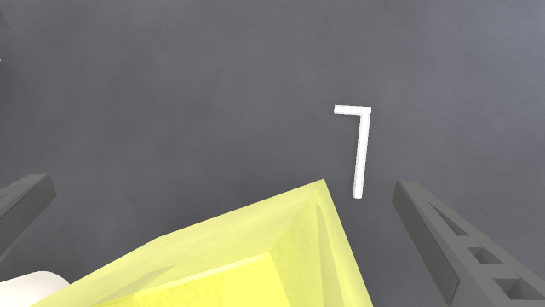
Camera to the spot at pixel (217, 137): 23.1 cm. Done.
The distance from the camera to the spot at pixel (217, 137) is 23.1 cm.
